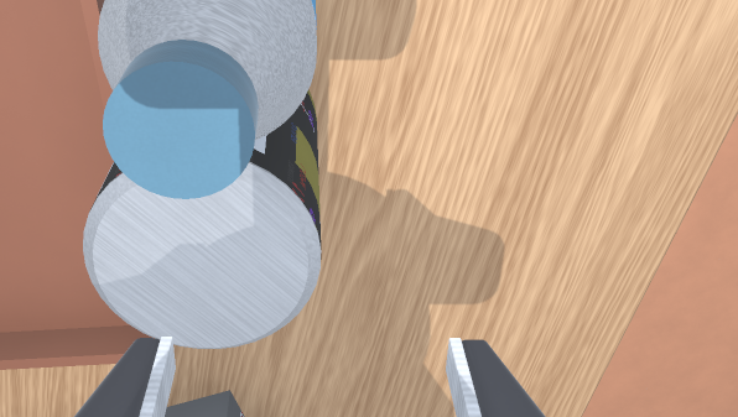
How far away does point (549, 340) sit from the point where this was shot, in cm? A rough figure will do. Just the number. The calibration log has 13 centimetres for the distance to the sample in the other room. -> 40
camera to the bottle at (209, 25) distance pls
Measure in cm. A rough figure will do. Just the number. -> 16
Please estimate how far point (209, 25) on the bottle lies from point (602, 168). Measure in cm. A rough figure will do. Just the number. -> 24
